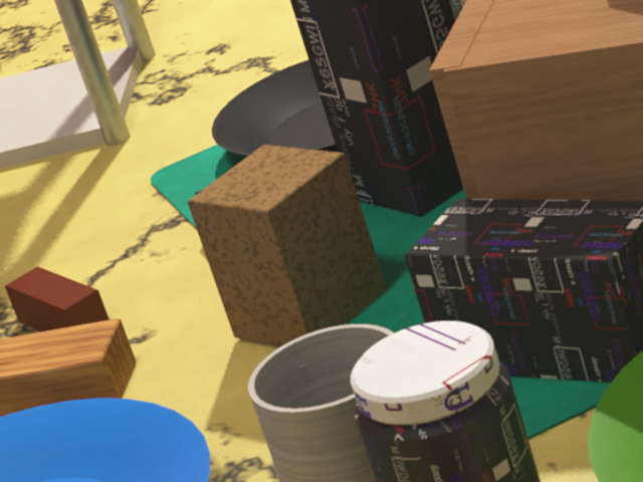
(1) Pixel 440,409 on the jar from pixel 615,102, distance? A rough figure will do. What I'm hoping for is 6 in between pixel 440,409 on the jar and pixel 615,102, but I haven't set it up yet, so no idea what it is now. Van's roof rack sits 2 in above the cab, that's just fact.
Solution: 11 in.
